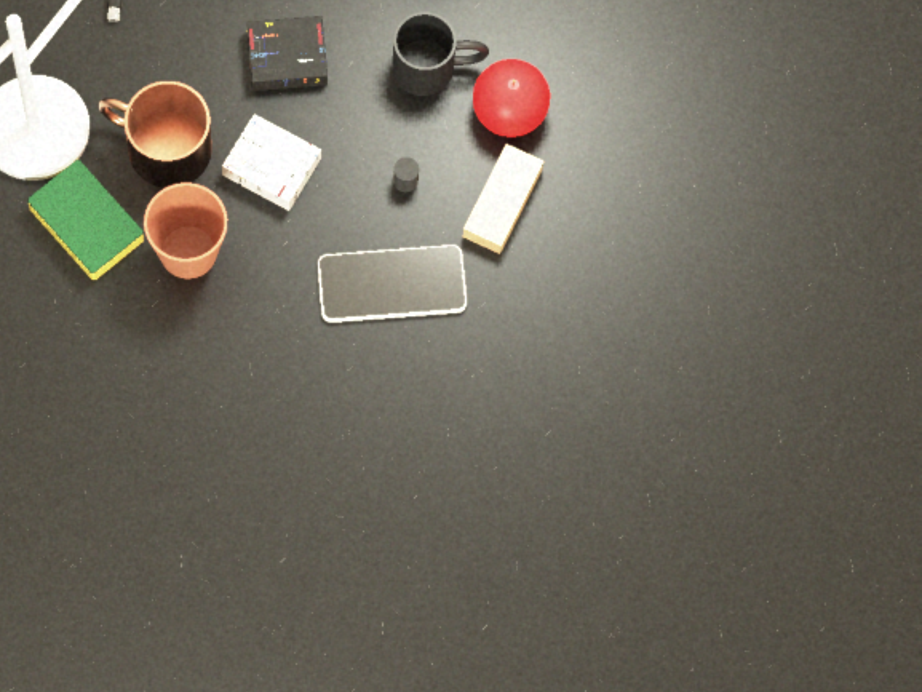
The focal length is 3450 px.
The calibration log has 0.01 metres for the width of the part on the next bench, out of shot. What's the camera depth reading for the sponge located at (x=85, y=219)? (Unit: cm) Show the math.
Real size ~ 7.2 cm
Edge pixels: (60, 241), (110, 197)
Size in the image = sqrt((110 - 60)**2 + (241 - 197)**2) = 67 px
Depth = focal length * real size / size in the image = 3450 * 7.2 / 67 = 370.7 cm
